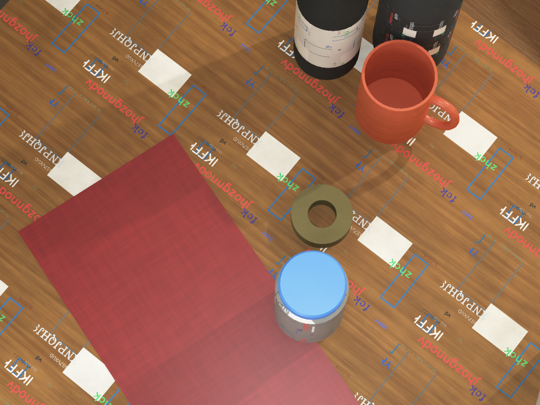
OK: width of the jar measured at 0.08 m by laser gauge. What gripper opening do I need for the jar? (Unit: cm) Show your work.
Real size ~ 8.0 cm (from the question)
There's nothing to calculate: the width is 8.0 cm.
